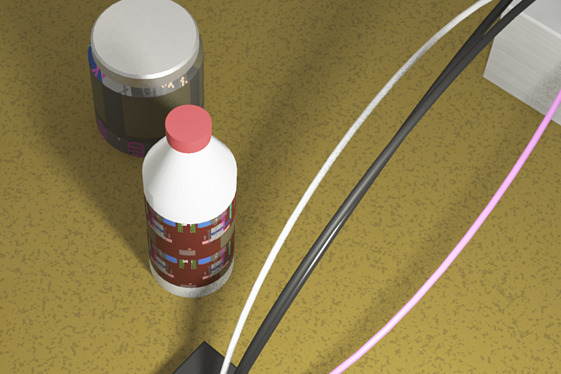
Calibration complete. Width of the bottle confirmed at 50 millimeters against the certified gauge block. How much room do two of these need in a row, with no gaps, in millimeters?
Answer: 100 millimeters.
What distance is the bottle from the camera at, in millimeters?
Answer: Approx. 656 millimeters.
